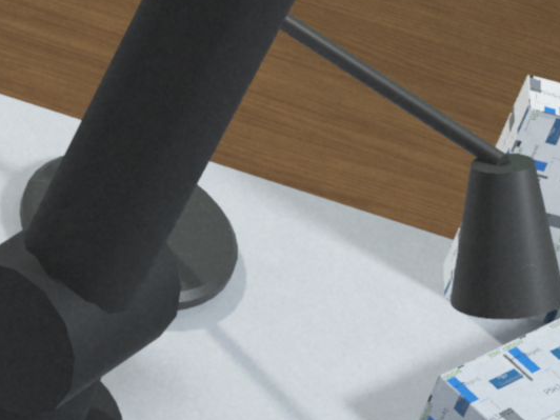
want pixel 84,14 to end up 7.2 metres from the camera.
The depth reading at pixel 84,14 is 4.41 metres.
